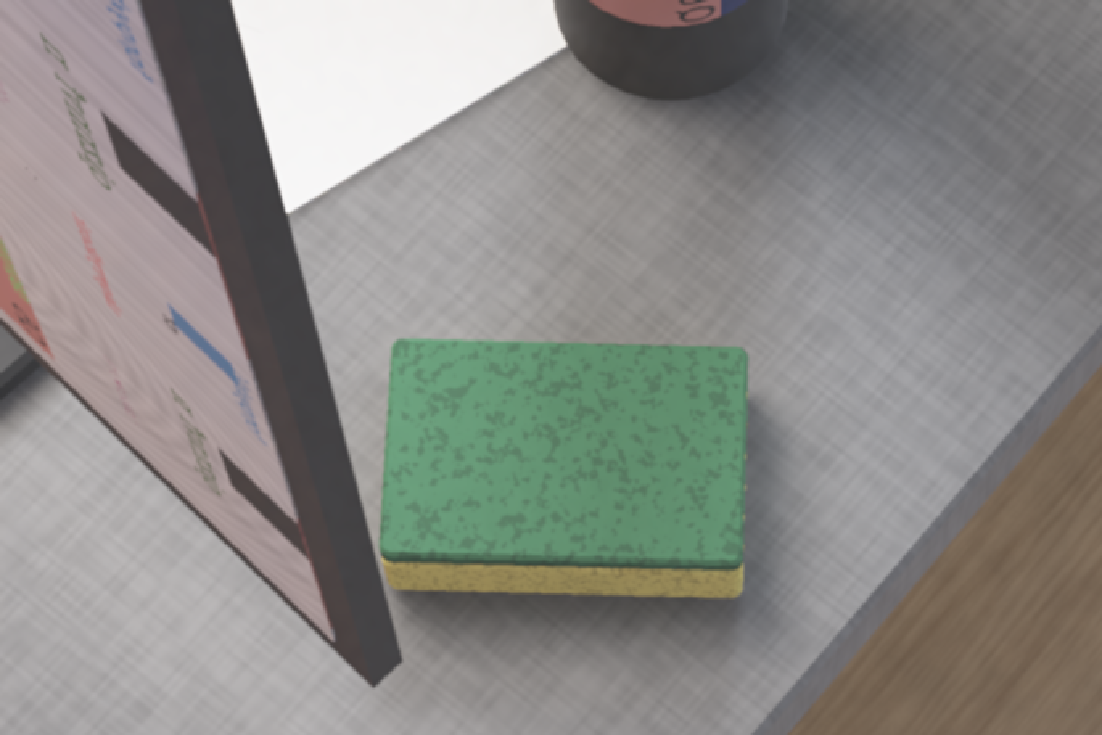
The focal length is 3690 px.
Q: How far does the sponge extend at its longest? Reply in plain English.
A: Estimated 8.5 centimeters.
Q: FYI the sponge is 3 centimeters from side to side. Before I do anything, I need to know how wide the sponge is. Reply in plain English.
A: That's given as 3 centimeters.
